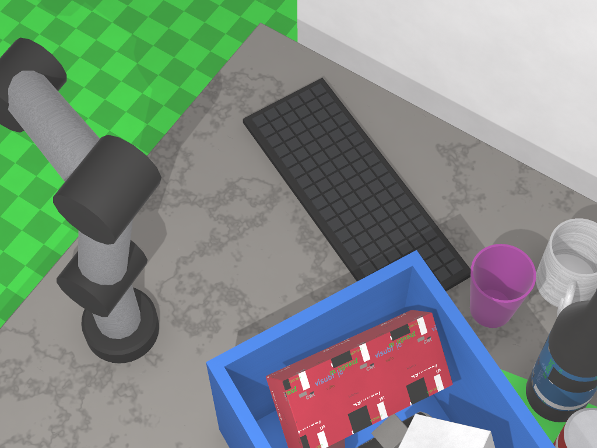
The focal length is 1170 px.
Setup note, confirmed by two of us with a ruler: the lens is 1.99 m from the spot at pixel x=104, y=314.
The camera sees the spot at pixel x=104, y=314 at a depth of 1.99 m.
